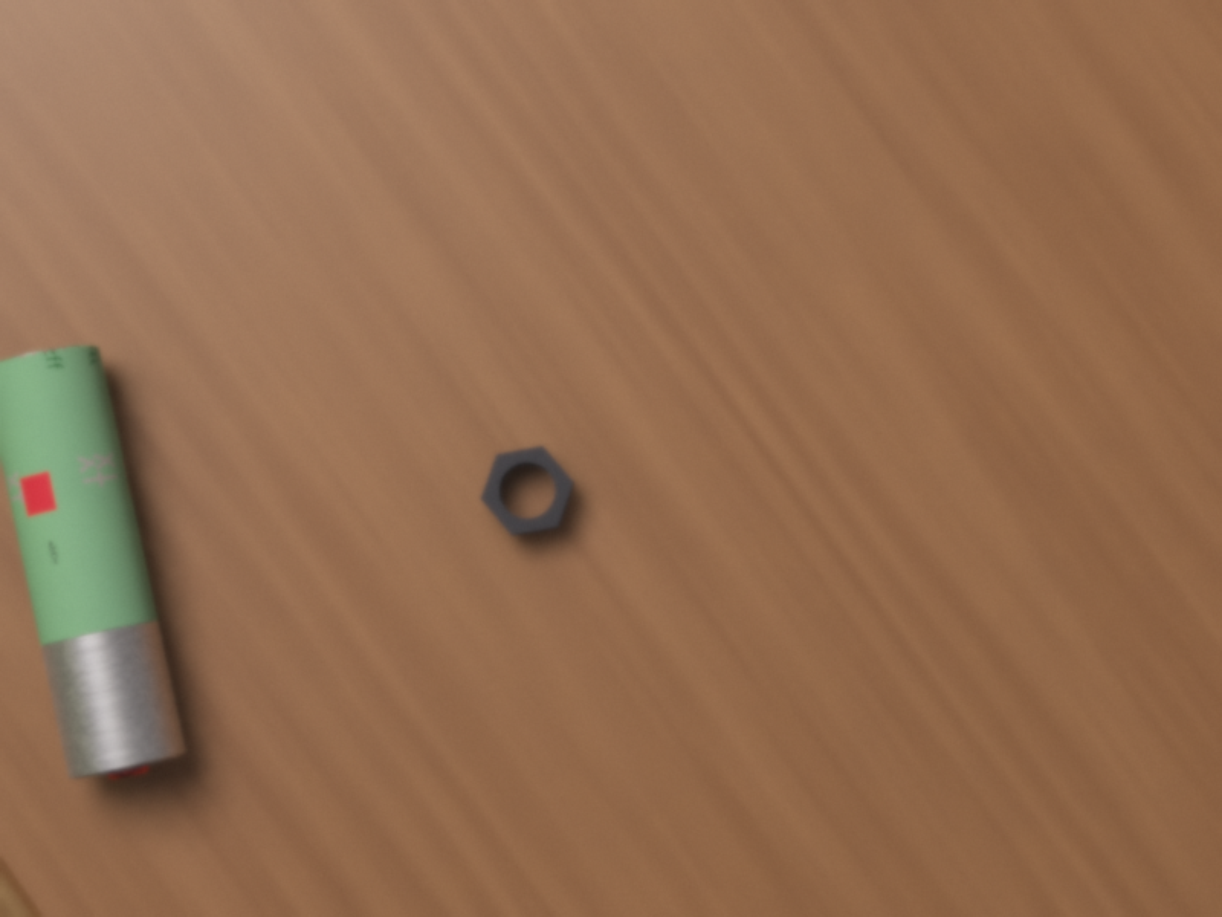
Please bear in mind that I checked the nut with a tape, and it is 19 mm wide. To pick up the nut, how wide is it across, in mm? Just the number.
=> 19
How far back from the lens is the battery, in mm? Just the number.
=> 642
